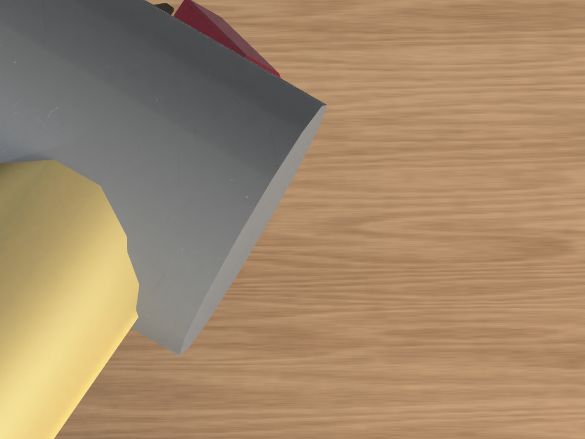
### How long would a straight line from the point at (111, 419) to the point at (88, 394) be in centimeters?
2.9 cm

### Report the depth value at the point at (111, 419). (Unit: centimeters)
197.2 cm

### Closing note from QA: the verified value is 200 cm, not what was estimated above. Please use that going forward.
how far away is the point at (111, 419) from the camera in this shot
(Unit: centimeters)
200 cm

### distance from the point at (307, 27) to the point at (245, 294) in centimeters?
24.9 cm

